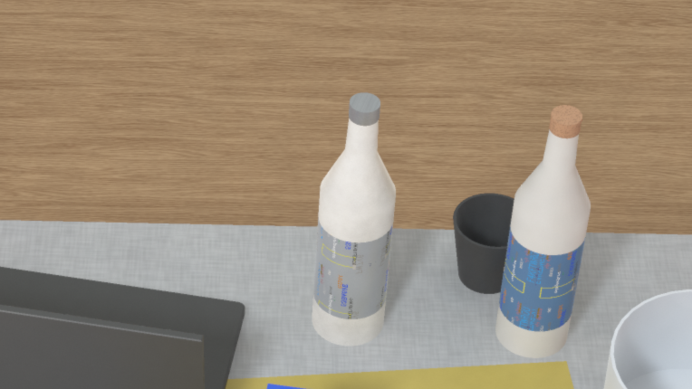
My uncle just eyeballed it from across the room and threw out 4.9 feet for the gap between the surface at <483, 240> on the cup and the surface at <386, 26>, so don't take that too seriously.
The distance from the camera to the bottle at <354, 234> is 7.1 feet.
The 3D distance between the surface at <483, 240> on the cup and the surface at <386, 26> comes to 4.4 feet.
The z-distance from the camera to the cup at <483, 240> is 7.8 feet.
